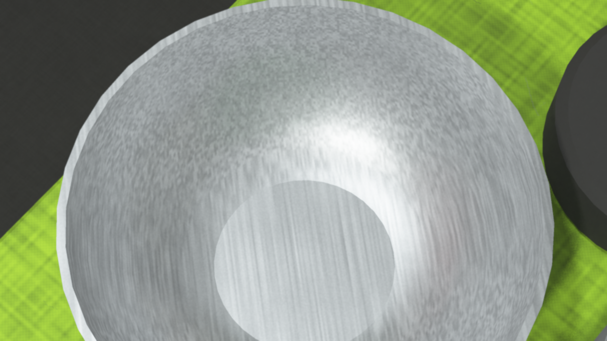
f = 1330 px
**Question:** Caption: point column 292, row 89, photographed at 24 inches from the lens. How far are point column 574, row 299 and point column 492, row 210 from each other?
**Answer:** 2.4 inches

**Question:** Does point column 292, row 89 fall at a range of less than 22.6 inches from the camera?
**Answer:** no

